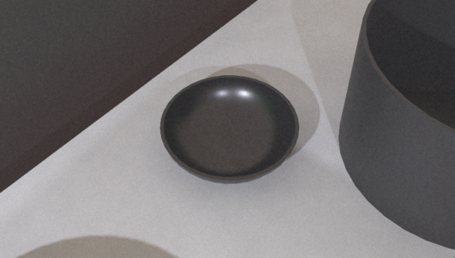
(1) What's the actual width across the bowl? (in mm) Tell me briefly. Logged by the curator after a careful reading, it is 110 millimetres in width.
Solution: 110 millimetres
